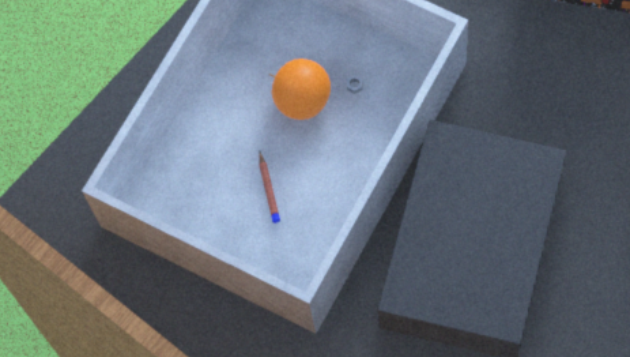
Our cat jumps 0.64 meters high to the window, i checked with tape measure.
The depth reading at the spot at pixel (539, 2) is 2.18 meters.
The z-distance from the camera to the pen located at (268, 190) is 2.1 meters.
